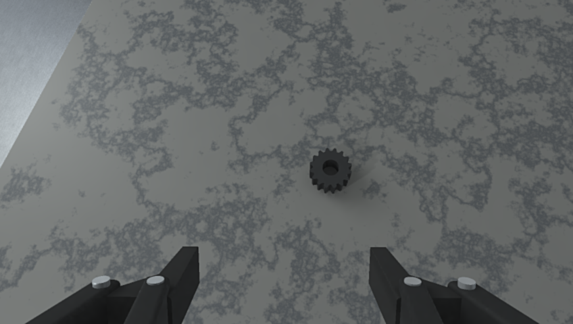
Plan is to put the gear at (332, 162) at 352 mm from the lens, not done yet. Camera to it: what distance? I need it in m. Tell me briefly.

The camera sees the gear at (332, 162) at a depth of 0.325 m.

